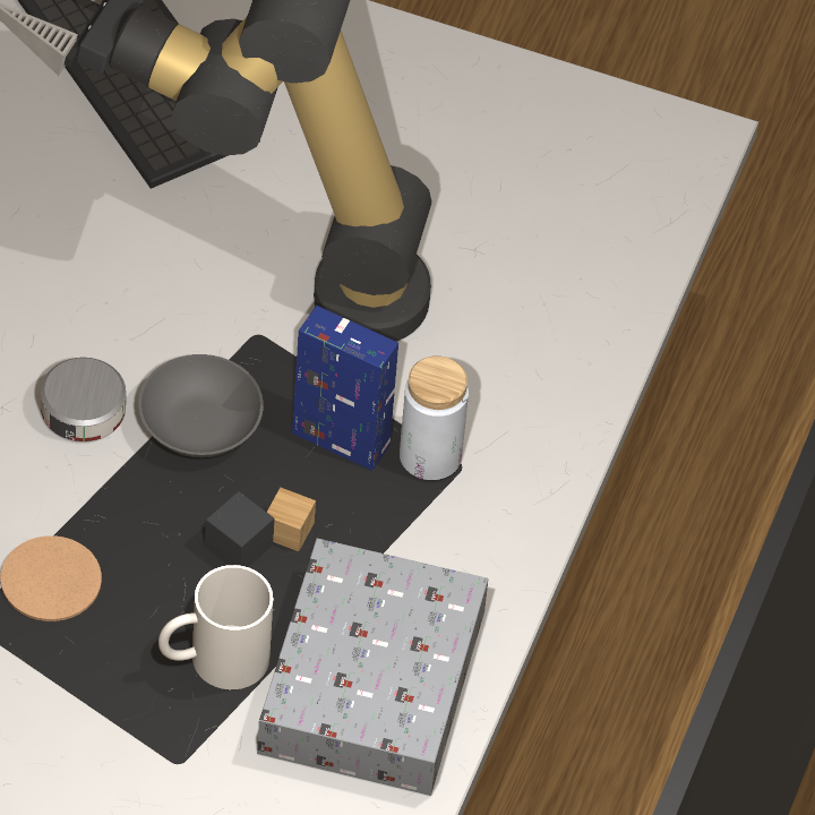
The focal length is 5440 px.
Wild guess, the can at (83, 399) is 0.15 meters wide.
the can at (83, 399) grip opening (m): 0.08
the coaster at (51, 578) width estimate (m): 0.1
